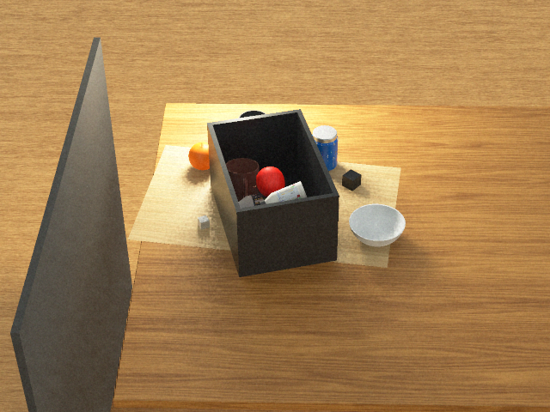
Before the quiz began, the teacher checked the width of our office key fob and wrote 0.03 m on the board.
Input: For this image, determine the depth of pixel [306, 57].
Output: About 5.15 m.
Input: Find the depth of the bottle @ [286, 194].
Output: About 2.83 m.
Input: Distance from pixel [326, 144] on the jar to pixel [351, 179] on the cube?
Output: About 0.12 m.
